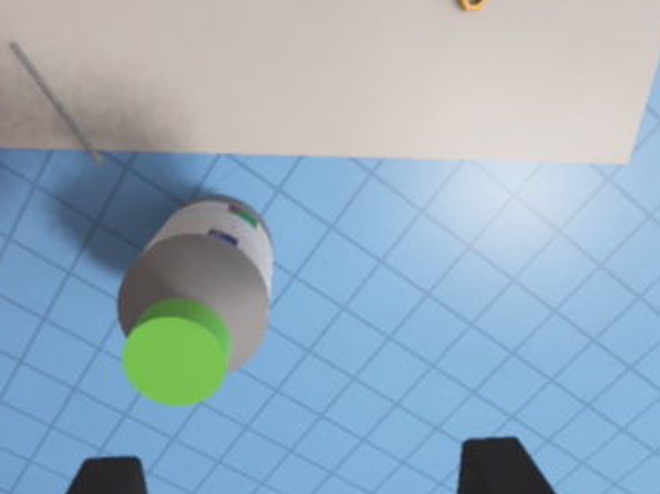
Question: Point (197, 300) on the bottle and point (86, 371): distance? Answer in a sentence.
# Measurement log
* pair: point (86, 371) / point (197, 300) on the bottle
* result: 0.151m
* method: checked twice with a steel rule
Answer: In the real scene, point (197, 300) on the bottle and point (86, 371) are separated by 0.151m, point to point.

